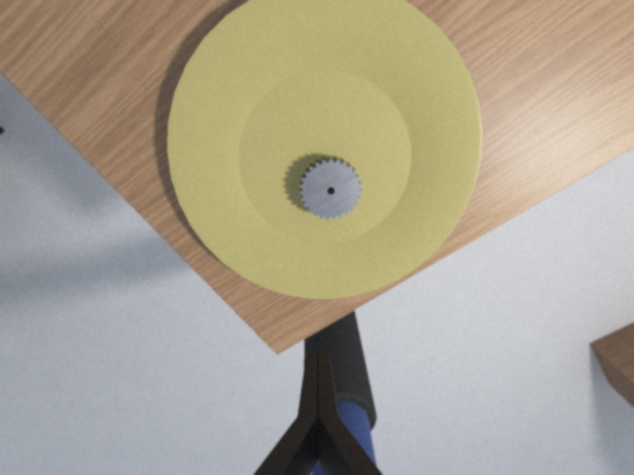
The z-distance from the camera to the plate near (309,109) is 28.5 cm.
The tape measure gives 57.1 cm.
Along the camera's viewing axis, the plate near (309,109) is 57.1 cm out.
